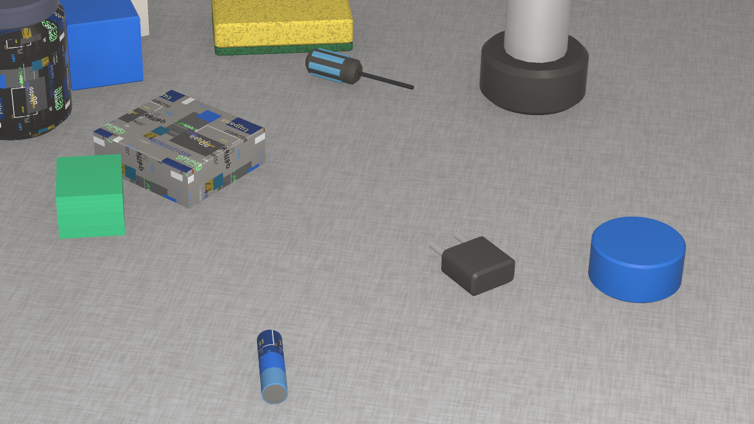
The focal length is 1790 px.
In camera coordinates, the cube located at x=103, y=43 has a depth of 125.3cm.
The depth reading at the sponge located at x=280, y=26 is 130.7cm.
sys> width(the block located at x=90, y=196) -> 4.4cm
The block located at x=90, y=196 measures 4.4cm across.
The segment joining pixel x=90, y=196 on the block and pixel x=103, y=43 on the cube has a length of 21.2cm.
